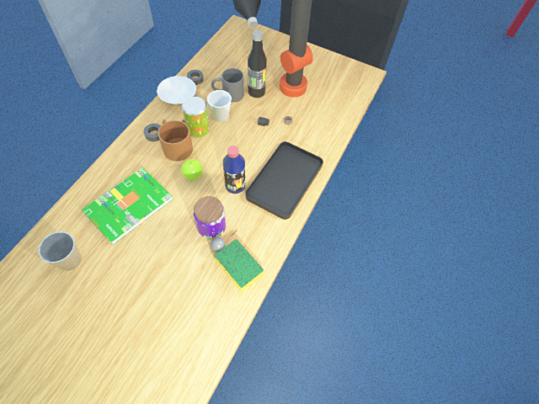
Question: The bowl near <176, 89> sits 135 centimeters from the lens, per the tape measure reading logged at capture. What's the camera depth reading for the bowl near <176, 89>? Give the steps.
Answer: Distance from the camera = 135.0 cm (as stated)
Answer: 135.0 cm
